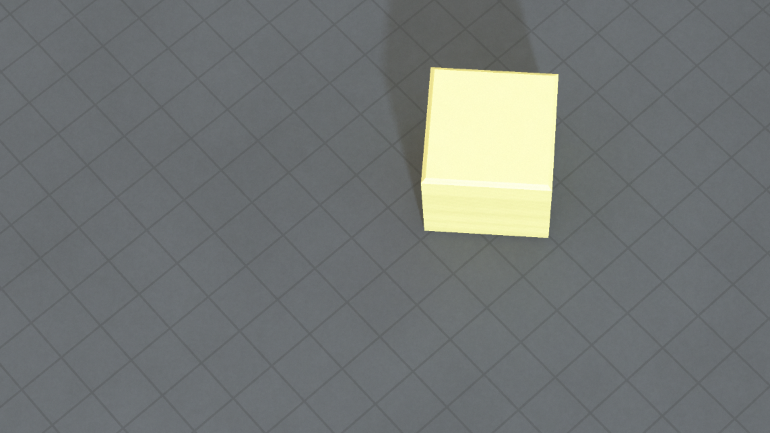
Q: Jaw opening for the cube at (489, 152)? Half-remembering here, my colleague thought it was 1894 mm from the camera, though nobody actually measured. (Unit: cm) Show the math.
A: Distance from the camera ~ 40.7 cm
Edge pixels: (423, 148), (553, 156)
Size in pixels = sqrt((553 - 423)**2 + (156 - 148)**2) = 130 px
Focal length ~ 1960 px
Actual size = distance from the camera * size in pixels / focal length = 40.7 * 130 / 1960 = 2.7 cm
